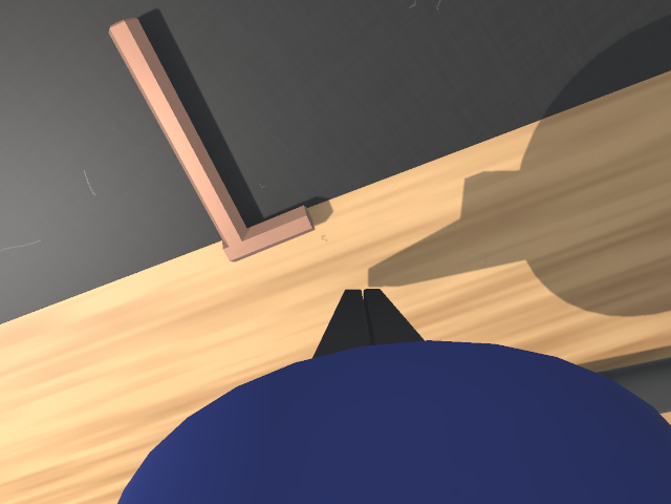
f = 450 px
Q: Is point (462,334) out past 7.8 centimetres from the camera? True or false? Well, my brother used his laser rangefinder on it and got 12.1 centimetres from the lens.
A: true
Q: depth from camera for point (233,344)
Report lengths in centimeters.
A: 12
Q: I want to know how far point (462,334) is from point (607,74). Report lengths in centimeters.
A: 7
